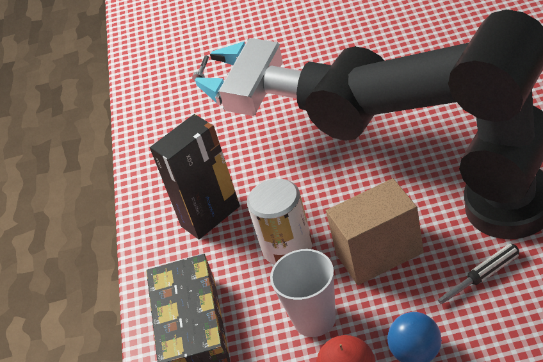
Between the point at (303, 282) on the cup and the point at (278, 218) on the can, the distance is 0.09 m.
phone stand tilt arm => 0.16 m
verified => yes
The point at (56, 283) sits 2.68 m from the camera.
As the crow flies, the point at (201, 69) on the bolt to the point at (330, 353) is 0.53 m.
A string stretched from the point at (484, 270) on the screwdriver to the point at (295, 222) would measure 0.26 m.
